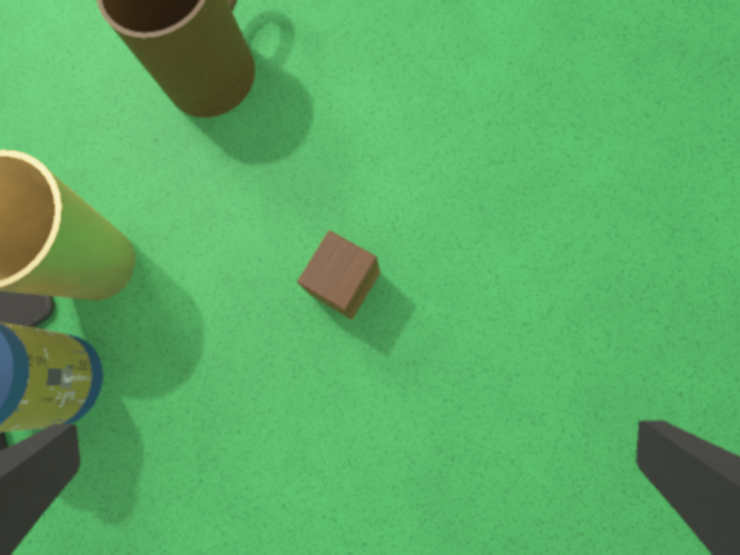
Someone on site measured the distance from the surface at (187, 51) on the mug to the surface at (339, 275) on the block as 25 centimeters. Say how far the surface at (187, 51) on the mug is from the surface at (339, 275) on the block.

25 centimeters

